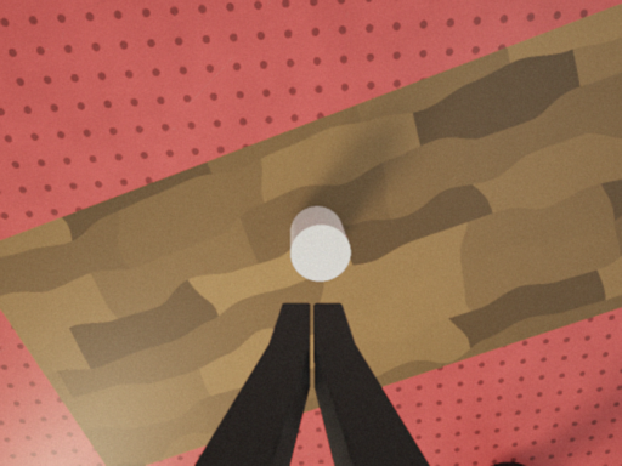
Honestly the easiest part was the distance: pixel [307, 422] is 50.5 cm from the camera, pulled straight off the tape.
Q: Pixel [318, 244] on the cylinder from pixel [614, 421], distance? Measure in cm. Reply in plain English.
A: 44.9 cm
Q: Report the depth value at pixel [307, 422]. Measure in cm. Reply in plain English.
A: You said it's 50.5 cm.
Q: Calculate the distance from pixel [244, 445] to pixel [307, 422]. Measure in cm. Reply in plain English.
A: It comes to 46.8 cm.
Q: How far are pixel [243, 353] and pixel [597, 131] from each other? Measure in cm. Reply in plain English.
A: Straight line: 42.1 cm.
